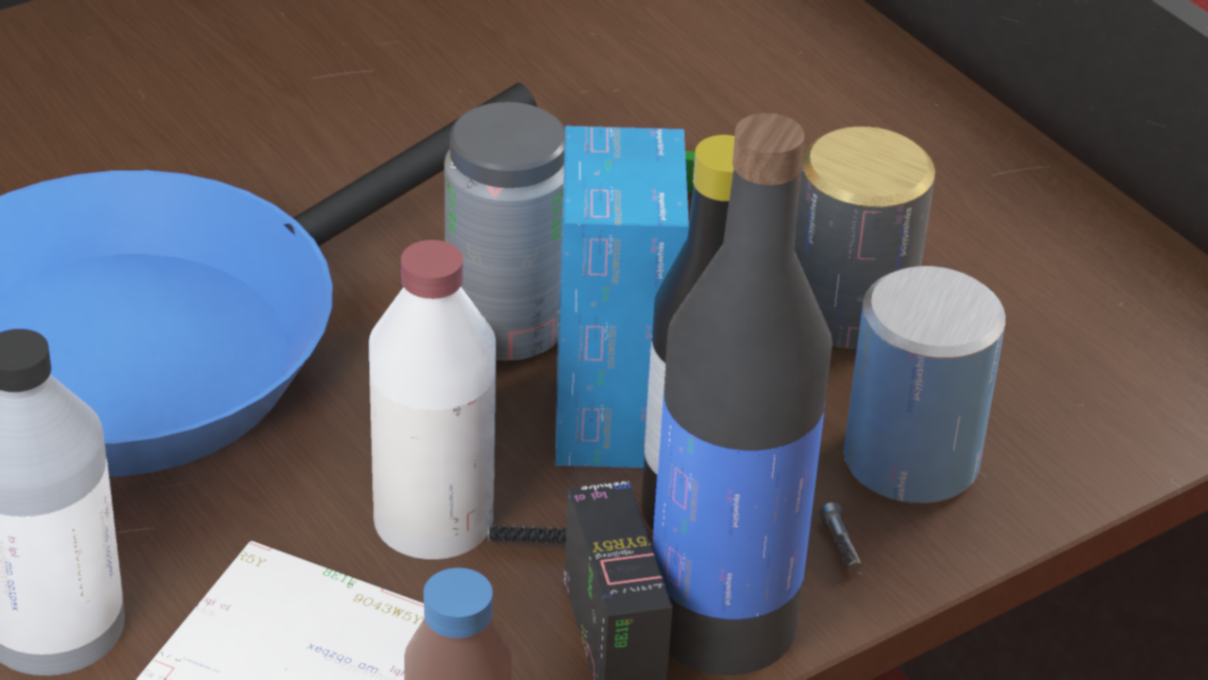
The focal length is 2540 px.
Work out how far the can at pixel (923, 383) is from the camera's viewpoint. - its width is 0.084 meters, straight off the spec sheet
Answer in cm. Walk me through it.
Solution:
Actual size ≈ 8.4 cm (as stated)
Opposite edges: (853, 375), (991, 394)
Size in pixels = √((991 − 853)² + (394 − 375)²) = 139 px
Distance from the camera = focal length × actual size / size in pixels = 2540 × 8.4 / 139 = 153.5 cm
